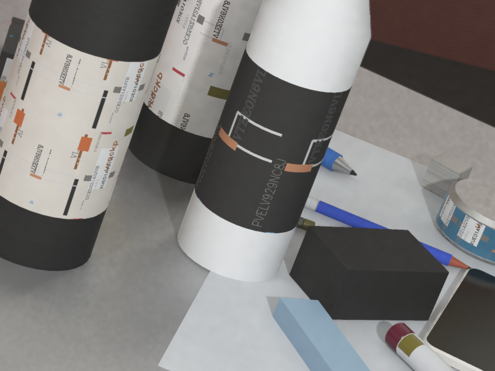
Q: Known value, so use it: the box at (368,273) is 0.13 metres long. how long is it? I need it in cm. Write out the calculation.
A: True span = 13.0 cm (as stated)
So the length is 13.0 cm.
